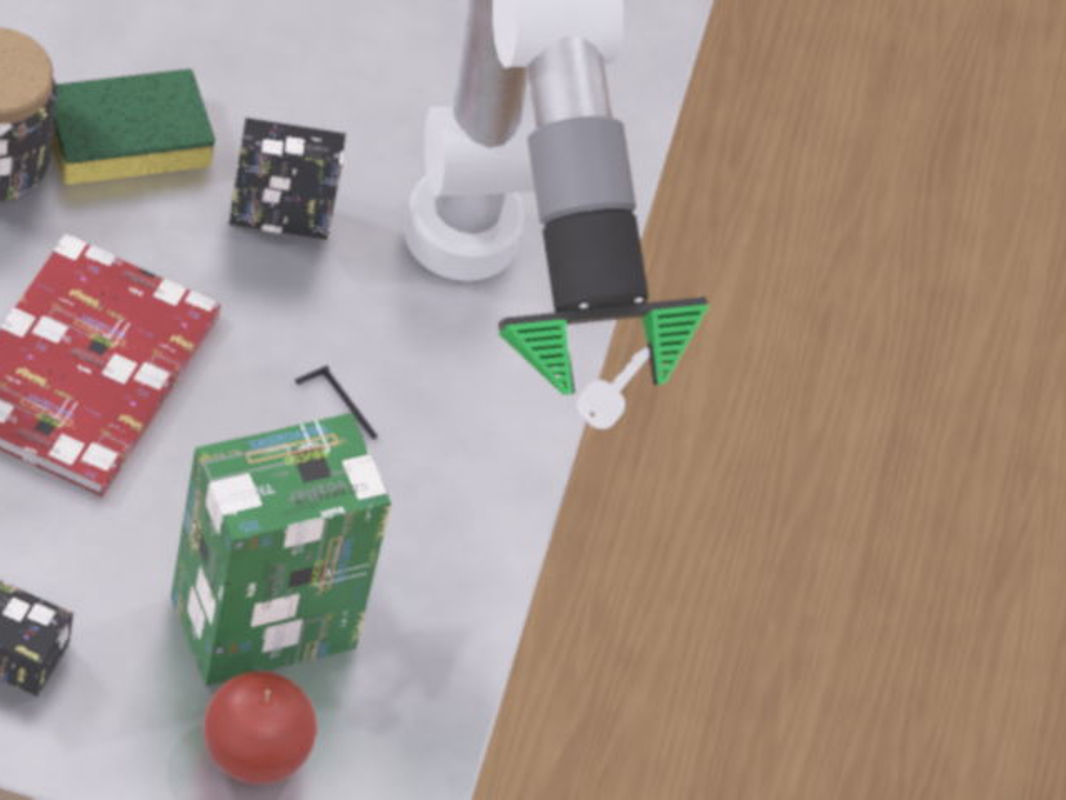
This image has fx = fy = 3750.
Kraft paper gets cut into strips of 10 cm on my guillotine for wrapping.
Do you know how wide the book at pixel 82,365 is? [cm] 12 cm
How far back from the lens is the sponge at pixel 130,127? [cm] 258 cm
